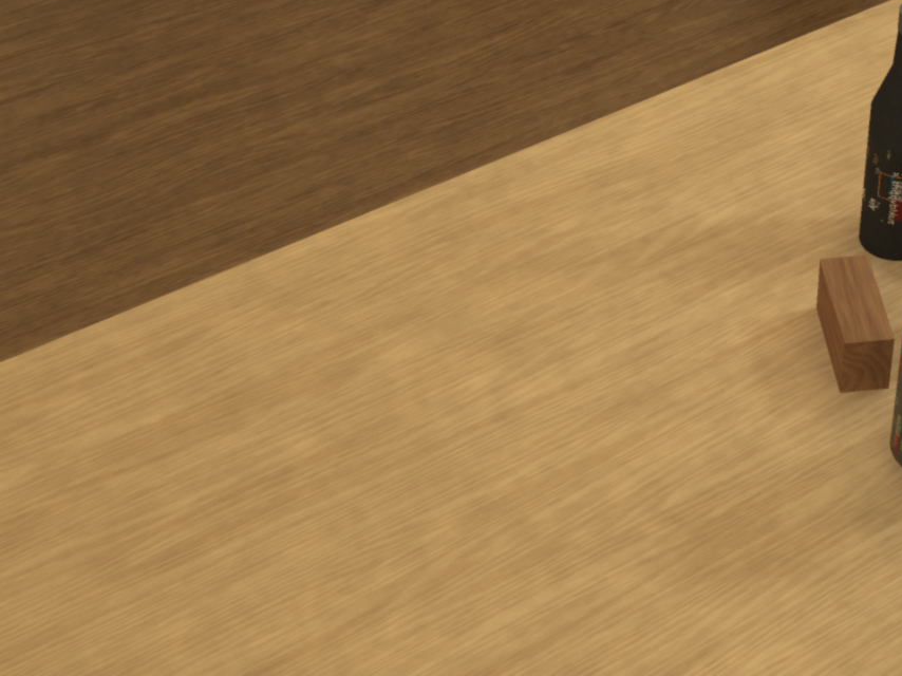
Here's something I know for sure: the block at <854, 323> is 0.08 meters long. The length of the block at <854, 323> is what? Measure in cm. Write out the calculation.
True span = 8.0 cm (as stated)
Answer: 8.0 cm
